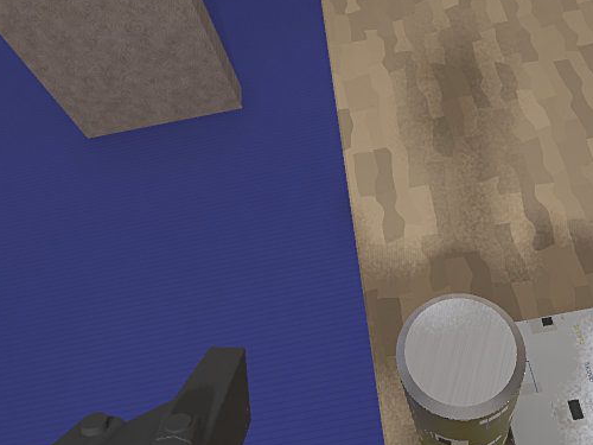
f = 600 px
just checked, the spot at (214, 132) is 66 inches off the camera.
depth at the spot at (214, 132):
66 inches
